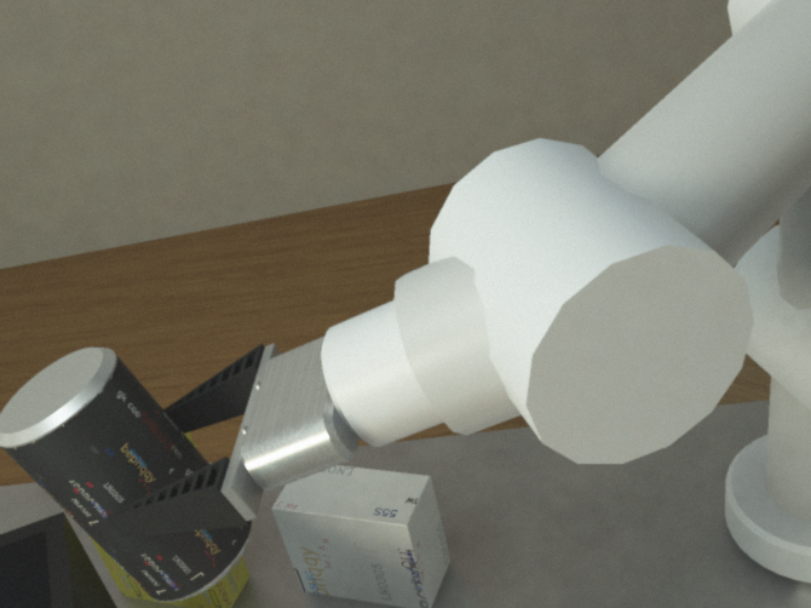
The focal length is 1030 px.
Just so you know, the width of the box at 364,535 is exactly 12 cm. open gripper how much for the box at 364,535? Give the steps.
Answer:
True span ≈ 12.0 cm (given)
Answer: 12.0 cm
